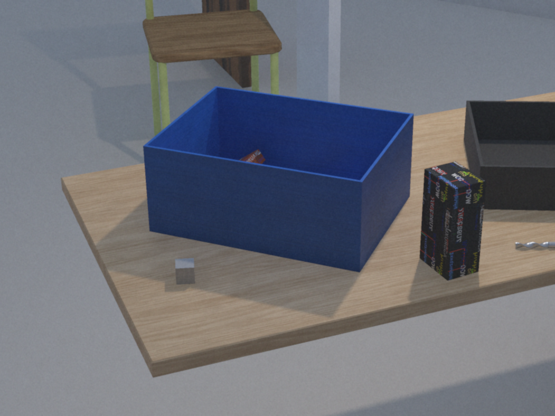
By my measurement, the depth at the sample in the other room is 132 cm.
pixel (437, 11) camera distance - 548 cm
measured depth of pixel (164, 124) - 377 cm
